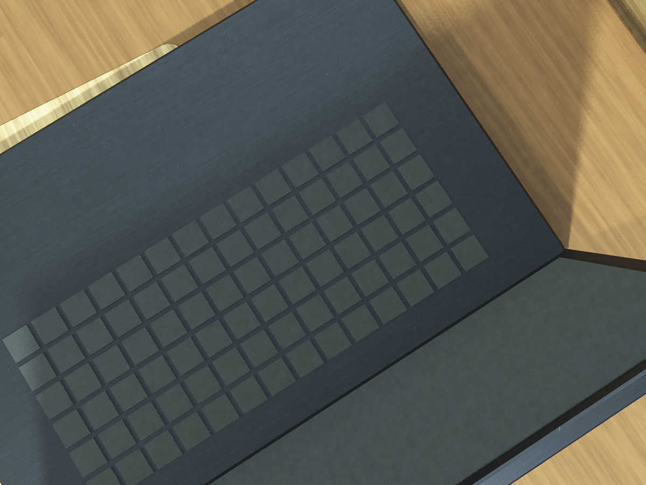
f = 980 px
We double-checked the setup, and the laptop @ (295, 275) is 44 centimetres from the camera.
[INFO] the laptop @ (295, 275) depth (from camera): 44 centimetres
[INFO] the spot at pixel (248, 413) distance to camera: 43.1 centimetres
